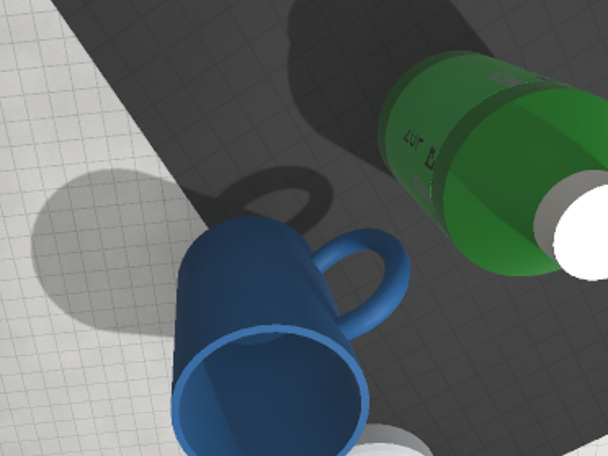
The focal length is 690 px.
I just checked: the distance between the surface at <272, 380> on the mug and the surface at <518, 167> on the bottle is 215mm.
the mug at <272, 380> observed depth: 443mm.
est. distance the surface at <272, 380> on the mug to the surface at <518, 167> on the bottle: 215mm.
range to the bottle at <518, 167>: 307mm.
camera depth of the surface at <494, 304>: 508mm.
